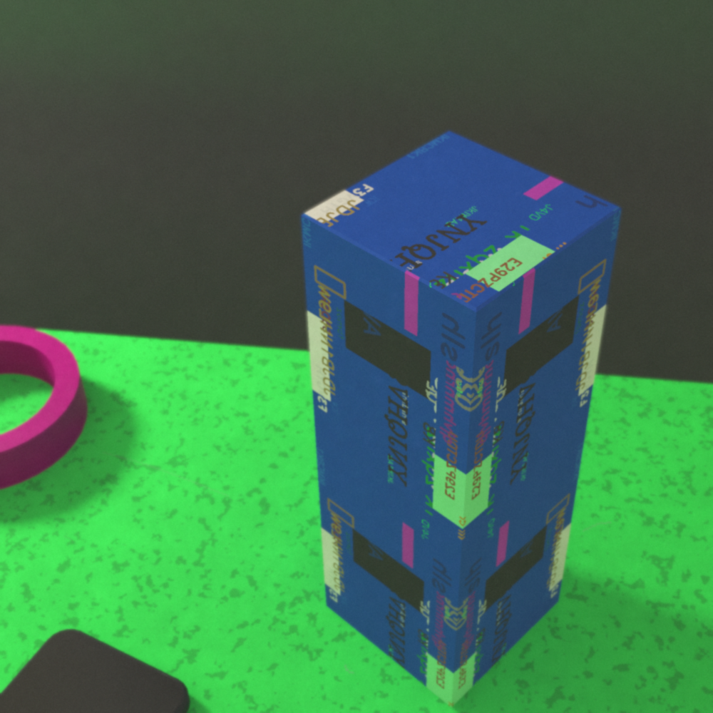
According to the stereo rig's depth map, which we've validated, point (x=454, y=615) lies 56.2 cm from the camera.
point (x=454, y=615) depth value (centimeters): 56.2
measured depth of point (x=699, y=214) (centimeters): 105.9
